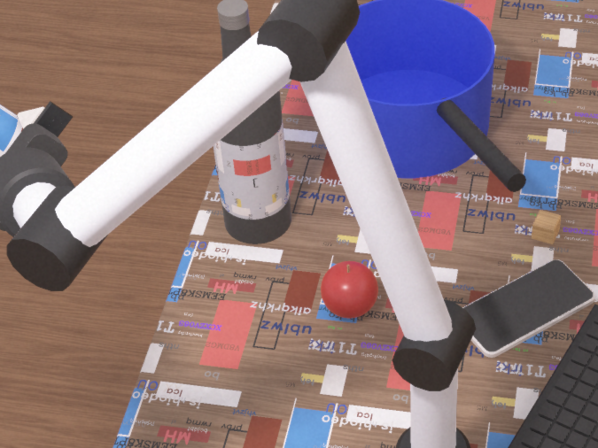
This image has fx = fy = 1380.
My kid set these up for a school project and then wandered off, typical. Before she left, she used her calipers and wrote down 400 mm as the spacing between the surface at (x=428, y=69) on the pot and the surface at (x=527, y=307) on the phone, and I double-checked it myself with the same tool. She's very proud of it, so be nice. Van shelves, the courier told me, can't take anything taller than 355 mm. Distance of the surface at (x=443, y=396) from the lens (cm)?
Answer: The surface at (x=443, y=396) sits 119.6 cm from the camera.
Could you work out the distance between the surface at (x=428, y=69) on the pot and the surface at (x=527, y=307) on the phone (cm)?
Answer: The surface at (x=428, y=69) on the pot and the surface at (x=527, y=307) on the phone are 40 cm apart.
